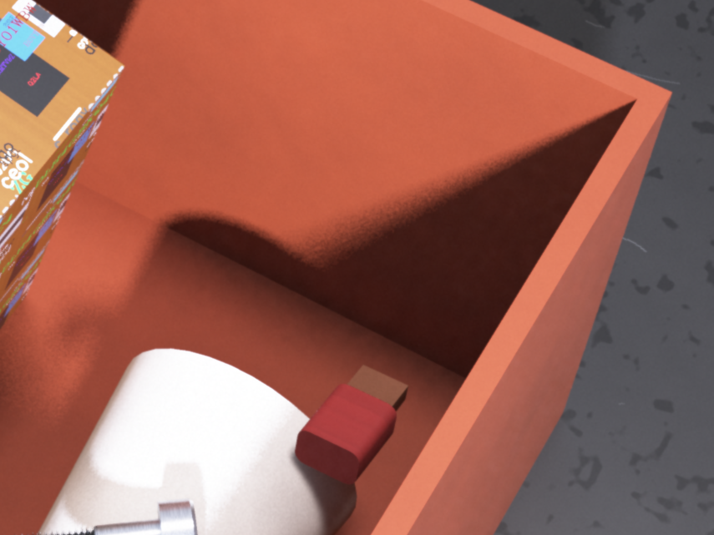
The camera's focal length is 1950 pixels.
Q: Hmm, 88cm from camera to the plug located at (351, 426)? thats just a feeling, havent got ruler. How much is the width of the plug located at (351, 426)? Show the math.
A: Distance ≈ 55.0 cm
Edge pixels: (325, 401), (382, 445)
Size in the image = √((382 - 325)² + (445 - 401)²) = 72 px
Physical size = distance × size in the image / focal length = 55.0 × 72 / 1950 = 2.0 cm
